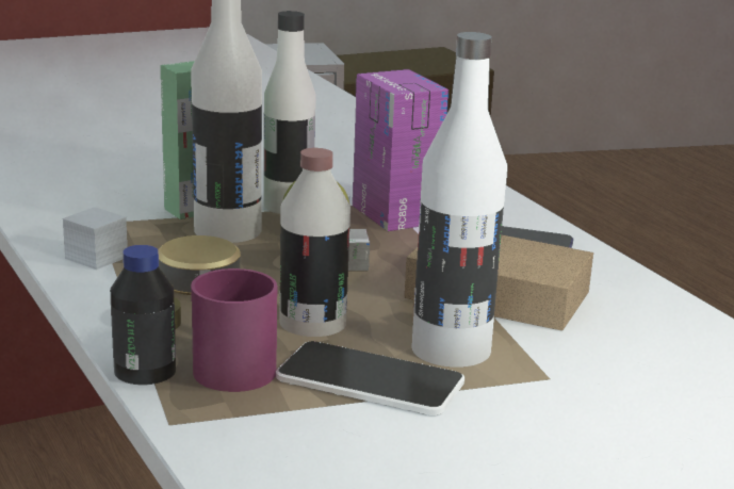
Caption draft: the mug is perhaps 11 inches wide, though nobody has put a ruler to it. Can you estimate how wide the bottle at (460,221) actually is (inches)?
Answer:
2.9 inches
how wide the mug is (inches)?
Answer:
2.9 inches
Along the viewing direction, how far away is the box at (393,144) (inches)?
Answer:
58.1 inches
